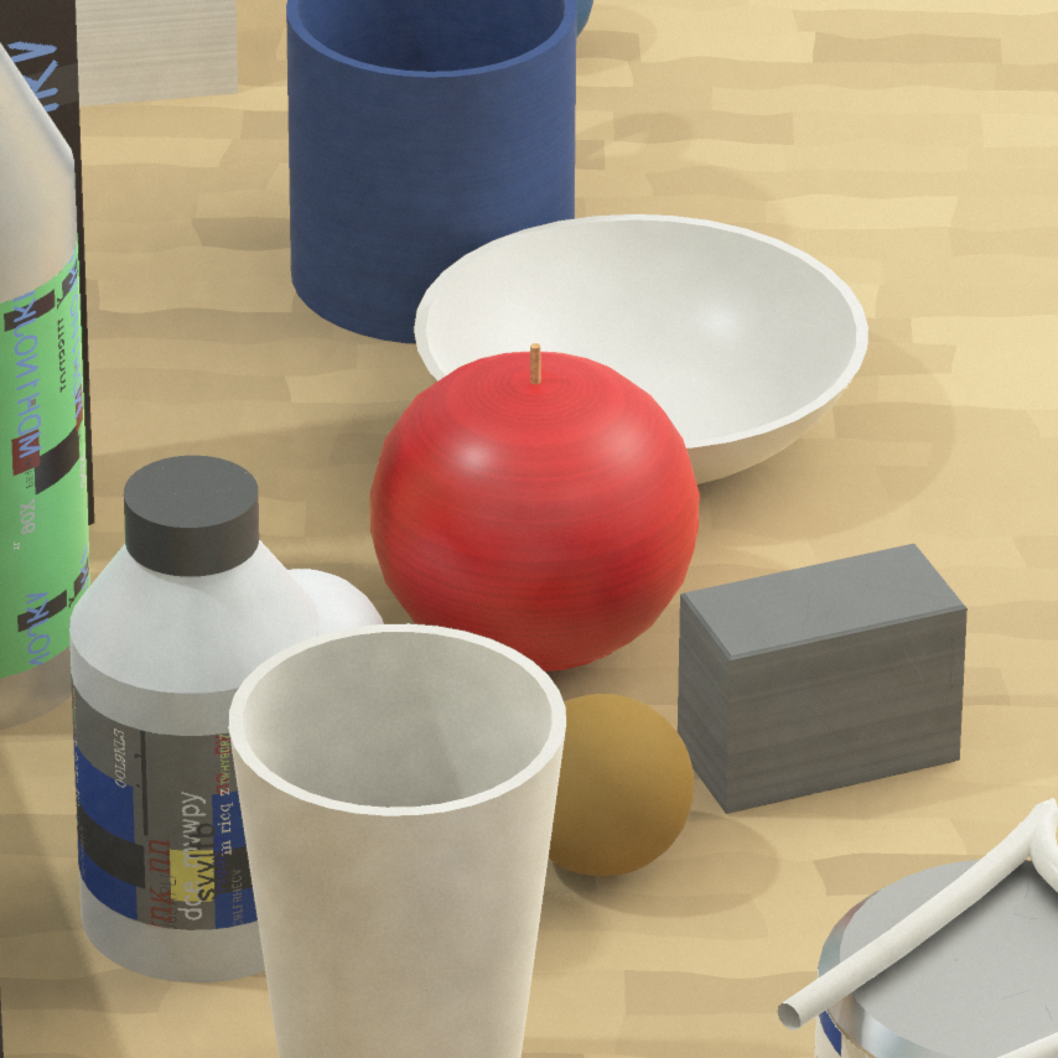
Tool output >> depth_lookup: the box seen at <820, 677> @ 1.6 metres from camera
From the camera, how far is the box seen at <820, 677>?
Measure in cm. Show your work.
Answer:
Distance from the camera = 160.0 cm (your figure)
Answer: 160.0 cm
